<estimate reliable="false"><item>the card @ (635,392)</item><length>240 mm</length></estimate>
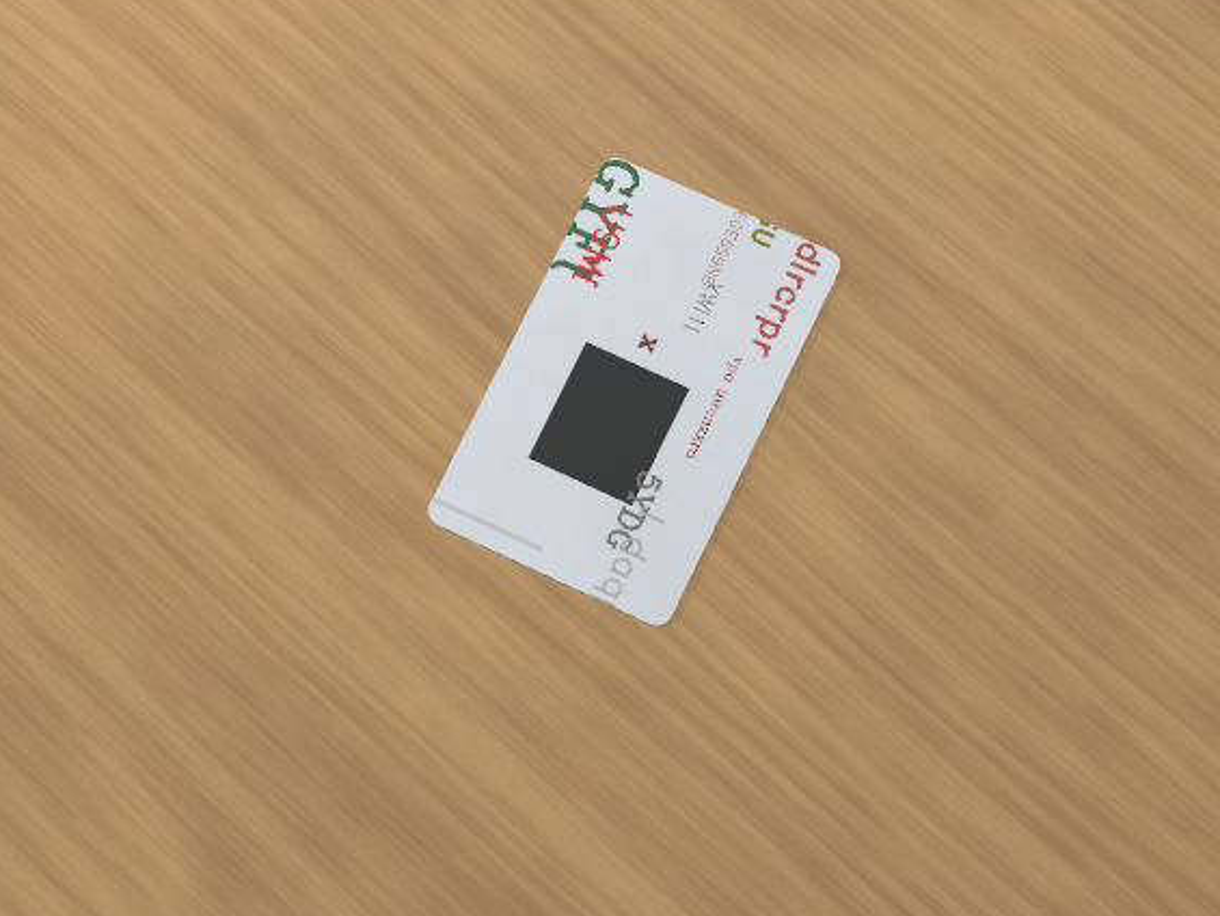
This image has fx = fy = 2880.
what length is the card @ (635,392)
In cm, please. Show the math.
Distance ~ 58.5 cm
Edge pixels: (544, 574), (724, 203)
Size in the image = sqrt((724 - 544)**2 + (574 - 203)**2) = 412 px
Physical size = distance * size in the image / focal length = 58.5 * 412 / 2880 = 8.4 cm
